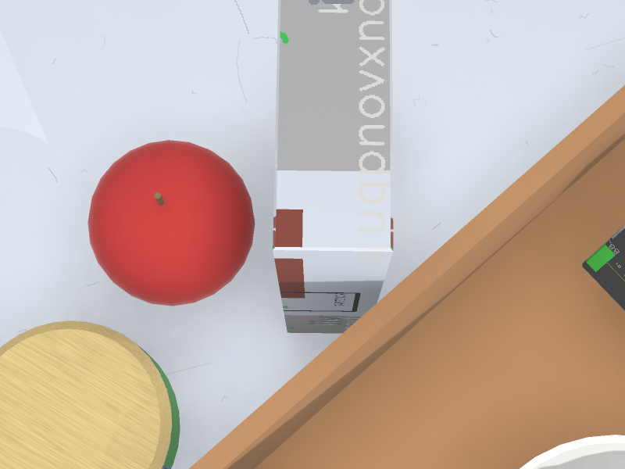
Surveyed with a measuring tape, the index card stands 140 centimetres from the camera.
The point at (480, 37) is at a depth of 49.7 centimetres.
